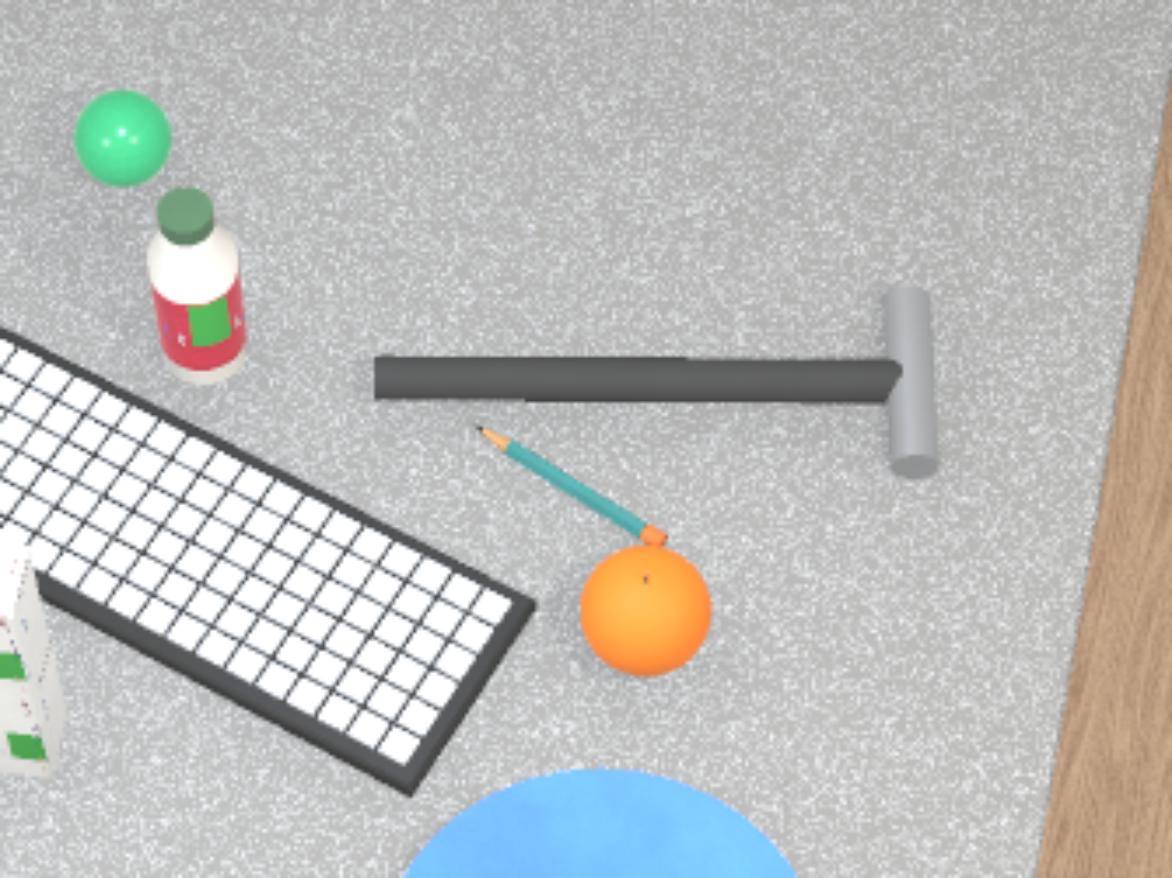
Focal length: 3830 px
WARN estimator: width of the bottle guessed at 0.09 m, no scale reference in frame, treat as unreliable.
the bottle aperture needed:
0.05 m
